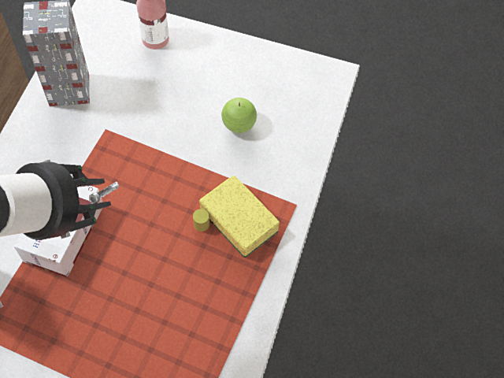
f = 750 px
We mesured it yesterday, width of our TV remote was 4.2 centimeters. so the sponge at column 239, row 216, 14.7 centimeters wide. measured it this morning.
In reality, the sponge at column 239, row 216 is 14.7 centimeters wide.
